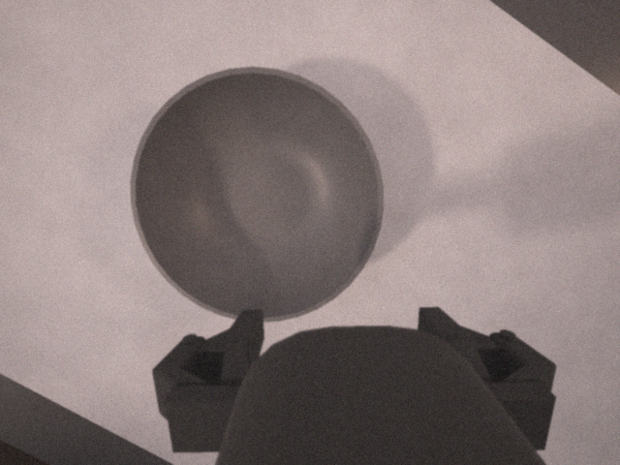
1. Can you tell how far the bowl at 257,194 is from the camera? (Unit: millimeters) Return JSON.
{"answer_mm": 208}
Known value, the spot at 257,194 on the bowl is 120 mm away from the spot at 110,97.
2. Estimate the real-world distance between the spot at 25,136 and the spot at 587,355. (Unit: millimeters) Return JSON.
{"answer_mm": 451}
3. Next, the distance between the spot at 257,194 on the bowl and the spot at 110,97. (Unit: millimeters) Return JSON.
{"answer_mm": 120}
